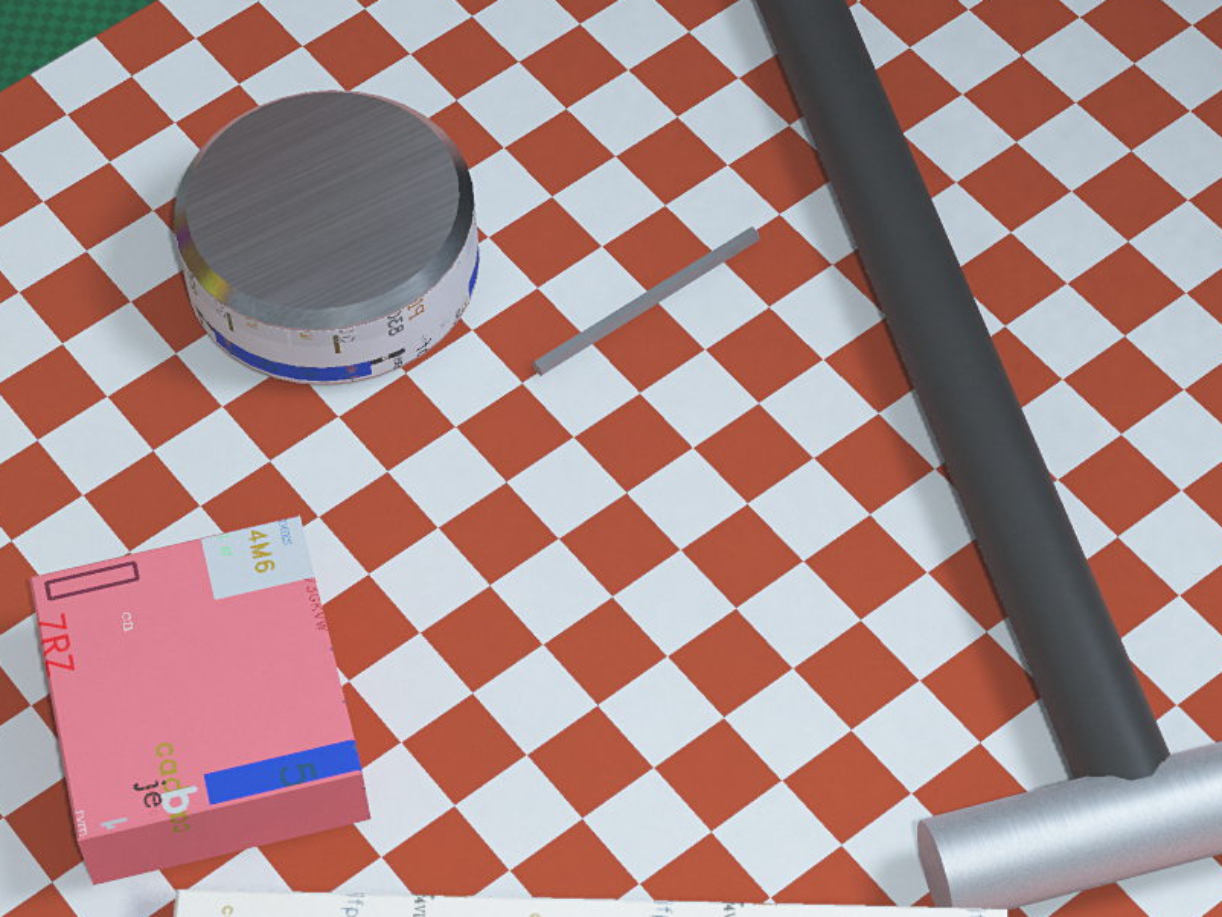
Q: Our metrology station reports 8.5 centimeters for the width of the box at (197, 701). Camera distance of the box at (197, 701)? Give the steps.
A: Actual span = 8.5 cm (your figure)
Endpoints: (58, 732), (335, 666)
Apparent span = √((335 − 58)² + (732 − 666)²) = 285 px
Focal length ≈ 3150 px
Depth = focal length × actual span ÷ apparent span = 3150 × 8.5 ÷ 285 = 93.9 cm
